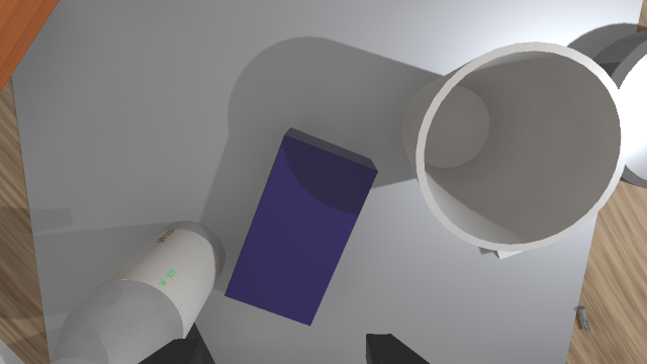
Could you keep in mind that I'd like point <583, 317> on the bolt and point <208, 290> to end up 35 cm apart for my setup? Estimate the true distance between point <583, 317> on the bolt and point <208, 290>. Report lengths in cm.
Somewhere around 24.1 cm.
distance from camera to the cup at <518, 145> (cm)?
The cup at <518, 145> sits about 20.8 cm away.
